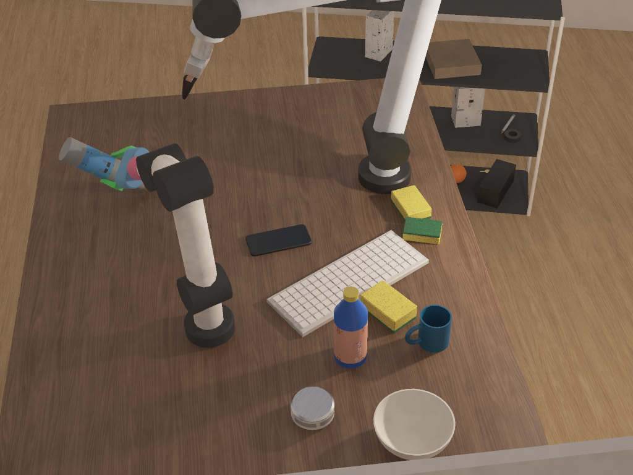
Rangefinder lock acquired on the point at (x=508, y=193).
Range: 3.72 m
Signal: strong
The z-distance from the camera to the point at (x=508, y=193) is 3.72 m.
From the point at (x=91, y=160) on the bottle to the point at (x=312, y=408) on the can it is 0.84 m.
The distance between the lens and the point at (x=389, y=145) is 2.26 m.
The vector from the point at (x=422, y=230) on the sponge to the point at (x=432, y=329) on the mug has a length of 0.35 m.
